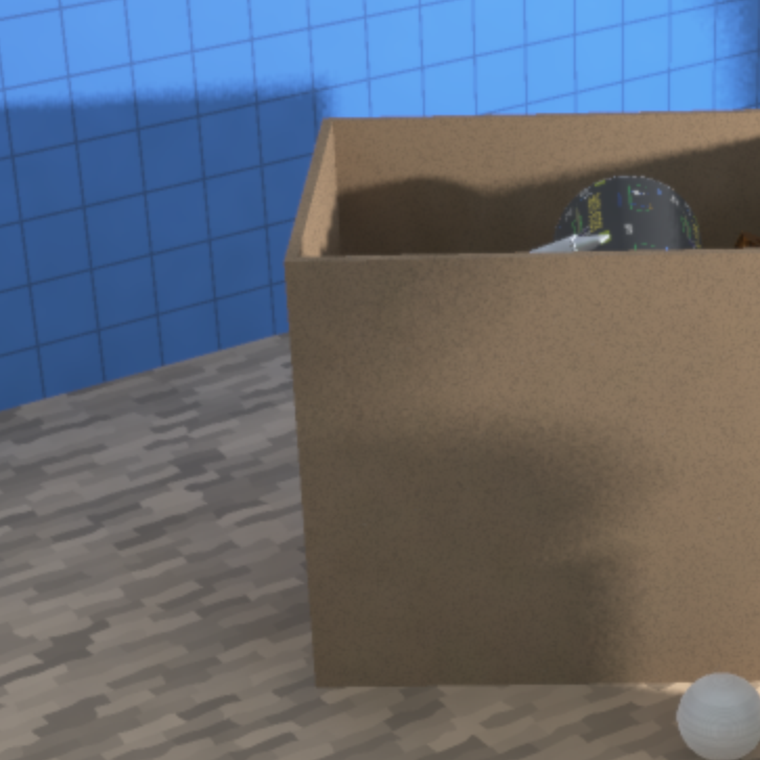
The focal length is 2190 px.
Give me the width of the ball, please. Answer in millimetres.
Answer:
39 mm
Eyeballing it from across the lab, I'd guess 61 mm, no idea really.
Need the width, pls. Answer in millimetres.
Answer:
39 mm
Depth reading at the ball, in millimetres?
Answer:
970 mm
